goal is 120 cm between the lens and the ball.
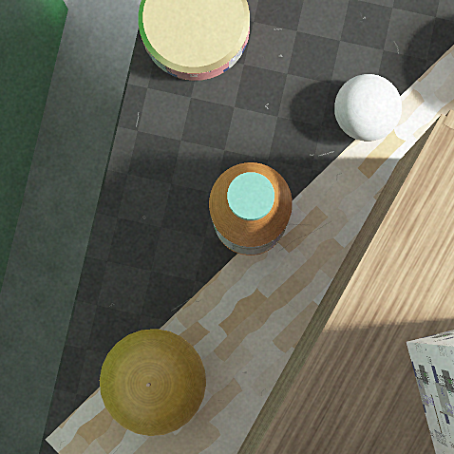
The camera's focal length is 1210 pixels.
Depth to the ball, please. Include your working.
Actual size ~ 5.0 cm
Endpoints: (334, 107), (401, 107)
Size in pixels = 401 - 334 = 67 px
Distance from the camera = focal length * actual size / size in pixels = 1210 * 5.0 / 67 = 90.3 cm
